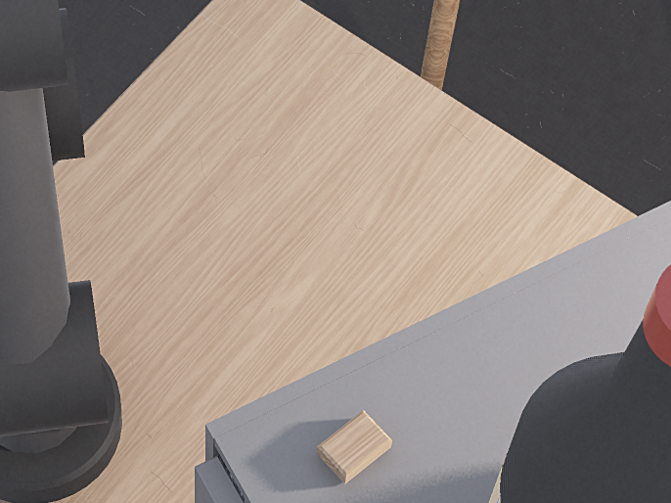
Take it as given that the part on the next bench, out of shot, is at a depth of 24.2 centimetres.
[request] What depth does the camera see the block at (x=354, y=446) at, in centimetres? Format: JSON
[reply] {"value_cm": 83.9}
